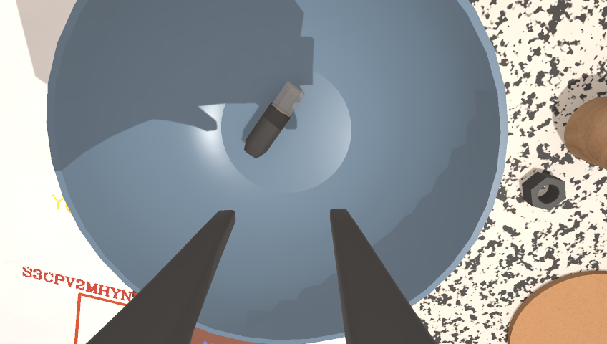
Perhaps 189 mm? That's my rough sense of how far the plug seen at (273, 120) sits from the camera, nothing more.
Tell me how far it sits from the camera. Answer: 193 mm
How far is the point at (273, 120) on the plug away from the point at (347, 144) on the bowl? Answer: 48 mm
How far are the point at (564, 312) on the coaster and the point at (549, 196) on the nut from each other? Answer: 91 mm
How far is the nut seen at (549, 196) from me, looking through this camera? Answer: 217 mm
